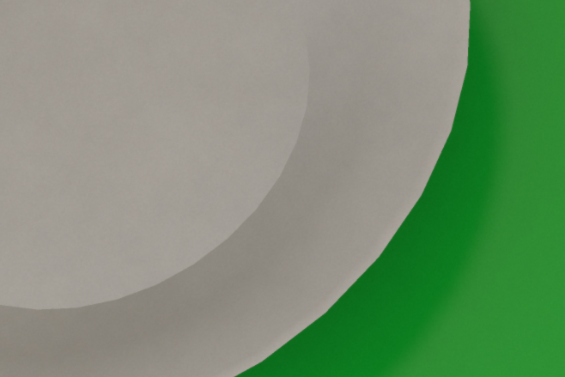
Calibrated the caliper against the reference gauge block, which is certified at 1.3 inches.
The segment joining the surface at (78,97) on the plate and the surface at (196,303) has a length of 3 inches.
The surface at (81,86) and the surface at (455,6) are 4 inches apart.
